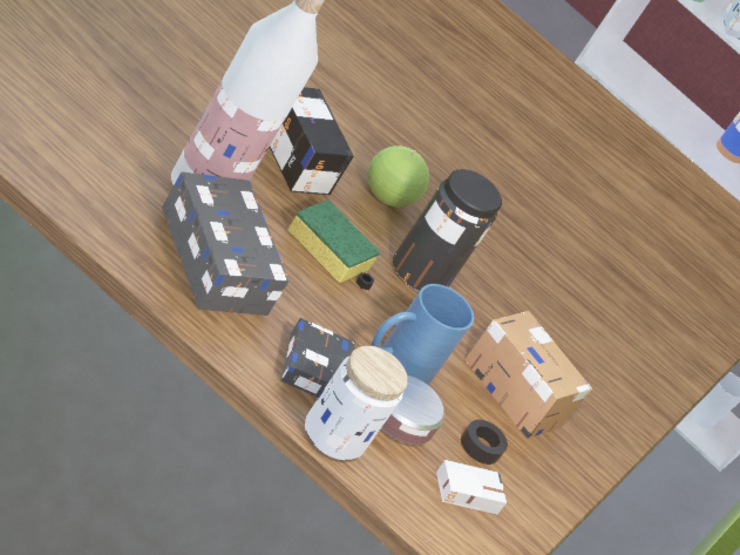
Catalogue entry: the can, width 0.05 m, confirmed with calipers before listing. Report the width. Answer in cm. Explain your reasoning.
Actual size: about 5.0 cm (as stated)
So the width is 5.0 cm.
